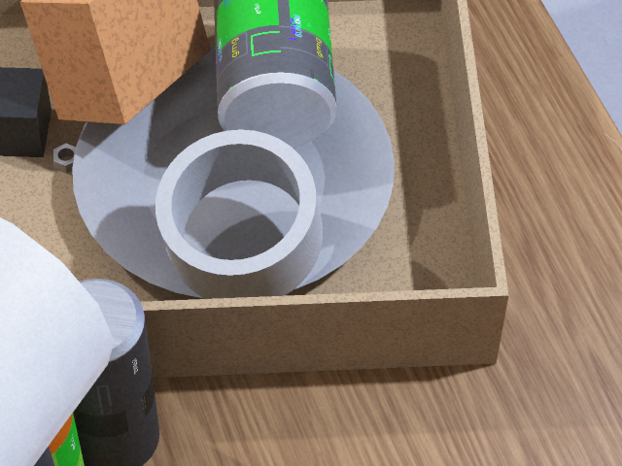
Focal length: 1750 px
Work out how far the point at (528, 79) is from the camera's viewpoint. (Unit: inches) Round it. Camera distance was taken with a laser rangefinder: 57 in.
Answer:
Using the given value, 57 in.
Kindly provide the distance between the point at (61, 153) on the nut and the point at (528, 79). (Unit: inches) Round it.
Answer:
It comes to 15 in.
